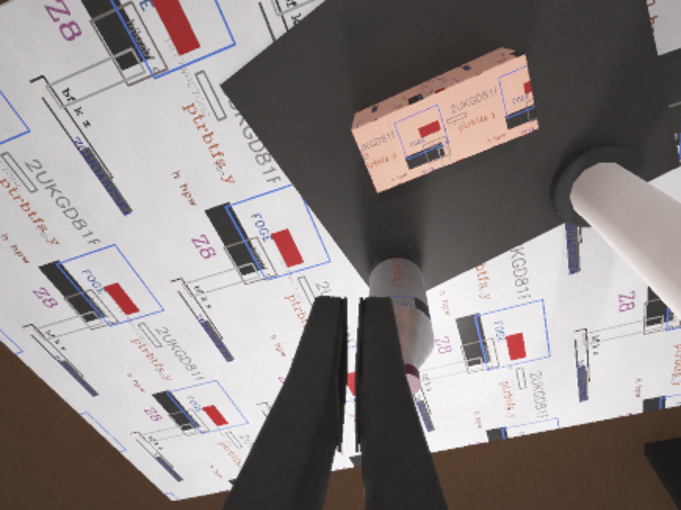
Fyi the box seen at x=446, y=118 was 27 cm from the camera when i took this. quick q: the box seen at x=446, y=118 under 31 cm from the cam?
Yes.
